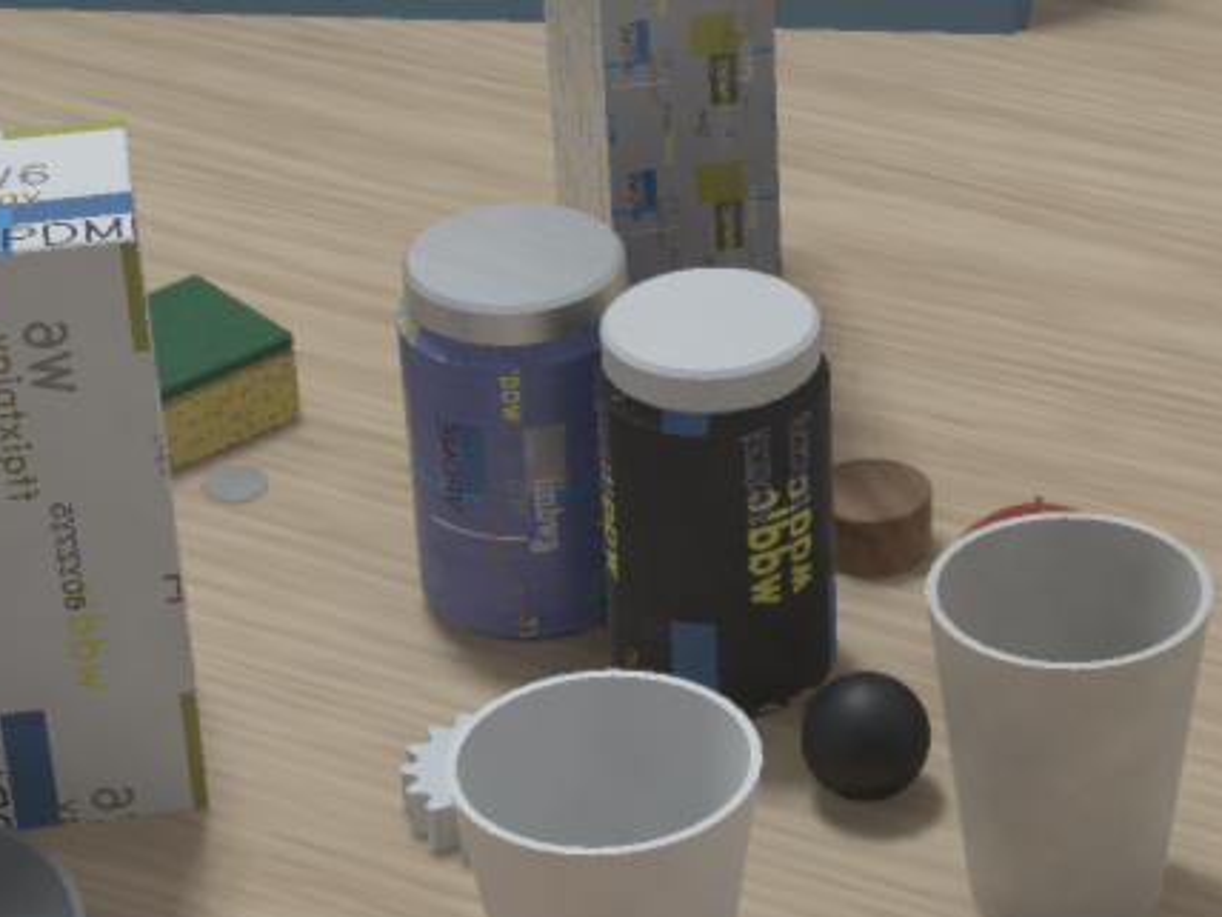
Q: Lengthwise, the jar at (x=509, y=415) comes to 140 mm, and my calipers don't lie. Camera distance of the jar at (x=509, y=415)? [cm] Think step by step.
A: Actual size ≈ 14.0 cm, as given
Opposite edges: (490, 636), (520, 203)
Apparent size = √((520 − 490)² + (636 − 203)²) = 434 px
Focal length ≈ 4250 px
Depth = focal length × actual size ÷ apparent size = 4250 × 14.0 ÷ 434 = 137.1 cm
